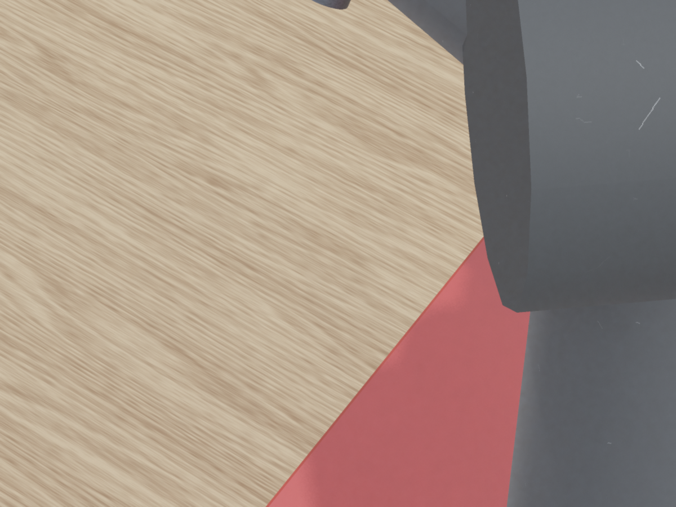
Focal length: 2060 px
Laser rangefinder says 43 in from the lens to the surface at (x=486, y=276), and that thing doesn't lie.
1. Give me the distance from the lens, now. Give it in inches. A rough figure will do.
43 in
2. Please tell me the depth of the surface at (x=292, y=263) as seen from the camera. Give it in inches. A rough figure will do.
74 in
